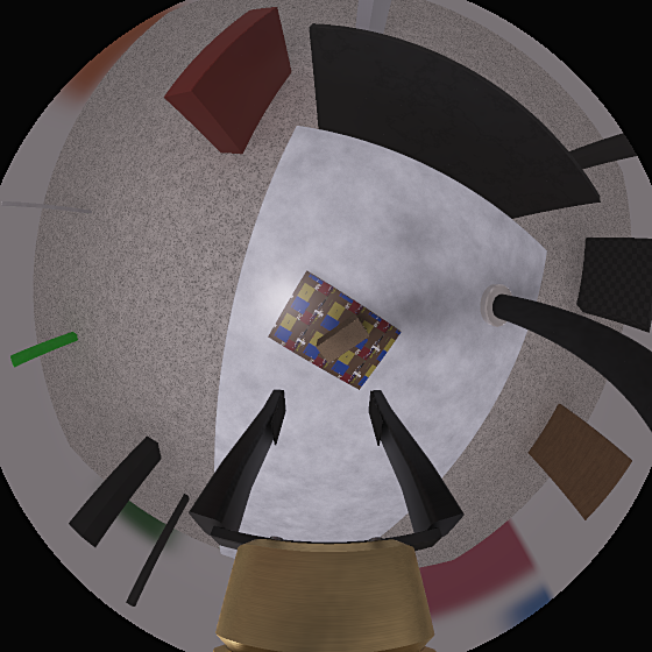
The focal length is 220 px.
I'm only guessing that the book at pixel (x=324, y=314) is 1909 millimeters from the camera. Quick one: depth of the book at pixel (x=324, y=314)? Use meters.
0.373 meters
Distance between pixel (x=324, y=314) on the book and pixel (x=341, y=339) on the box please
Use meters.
0.059 meters
